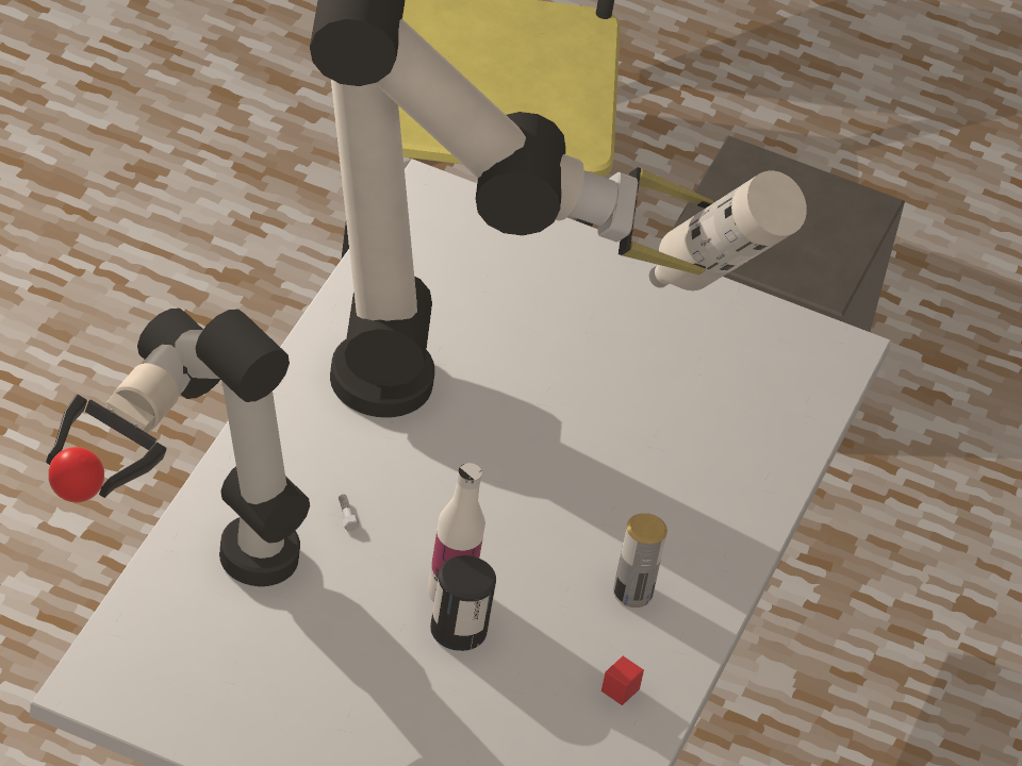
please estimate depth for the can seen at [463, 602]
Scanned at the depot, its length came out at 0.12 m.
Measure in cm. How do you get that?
Real size ~ 12.0 cm (from the question)
Endpoints: (455, 649), (471, 555)
Apparent size = sqrt((471 - 455)**2 + (649 - 555)**2) = 95 px
Focal length ~ 3720 px
Distance from the camera = focal length * real size / apparent size = 3720 * 12.0 / 95 = 469.9 cm
